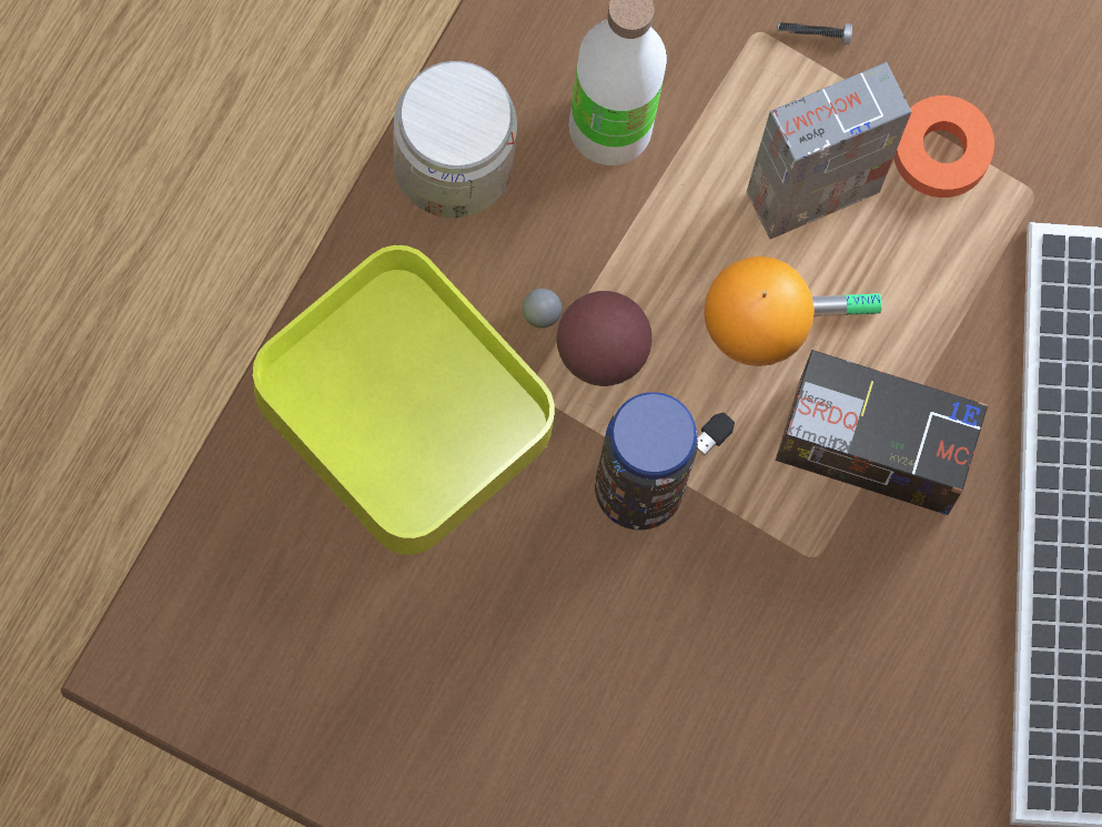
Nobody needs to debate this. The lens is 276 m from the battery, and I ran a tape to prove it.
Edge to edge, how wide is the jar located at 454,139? 8 cm.
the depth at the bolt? 281 cm.
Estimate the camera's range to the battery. I think there's been a mix-up: it looks like 276 cm, not 276 m.
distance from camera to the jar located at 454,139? 267 cm.
